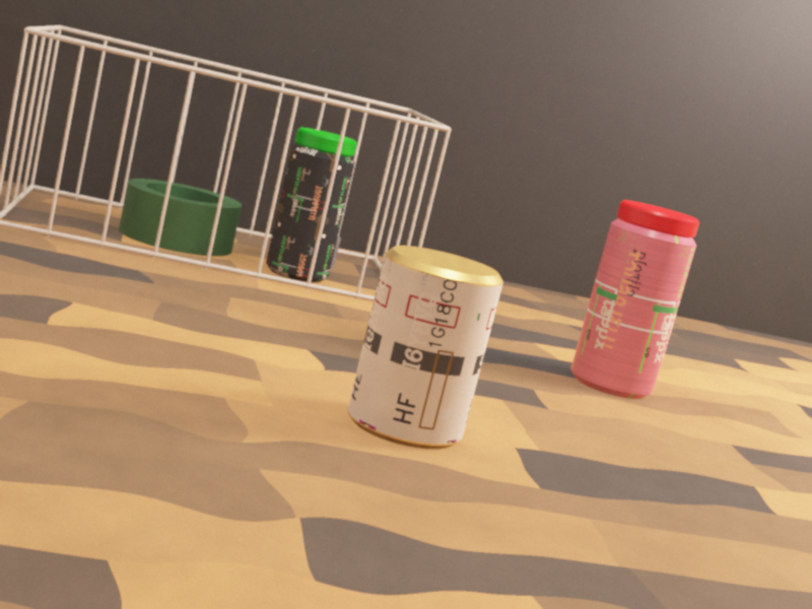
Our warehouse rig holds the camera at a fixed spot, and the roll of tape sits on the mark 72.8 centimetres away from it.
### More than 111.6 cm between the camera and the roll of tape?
Nope.

